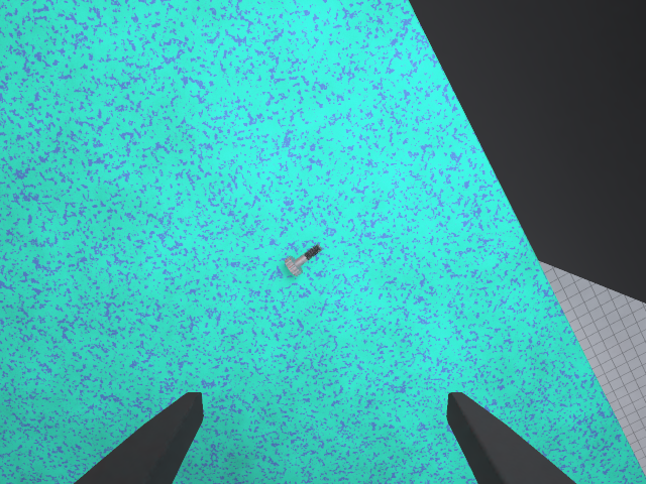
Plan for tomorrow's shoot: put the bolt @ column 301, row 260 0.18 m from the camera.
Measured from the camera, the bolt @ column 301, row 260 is 0.29 m away.
